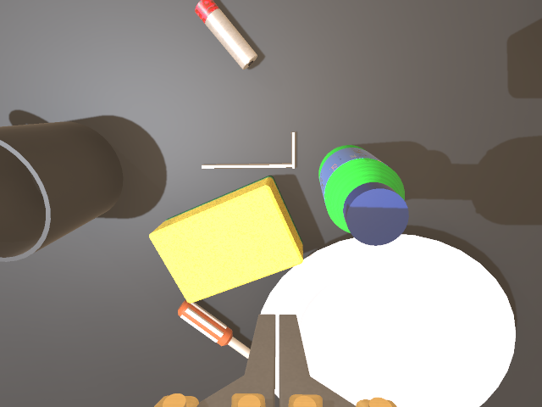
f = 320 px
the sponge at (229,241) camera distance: 0.241 m.
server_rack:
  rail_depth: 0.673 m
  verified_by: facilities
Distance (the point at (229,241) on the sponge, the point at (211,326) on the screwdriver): 0.1 m.
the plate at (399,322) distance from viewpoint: 0.287 m.
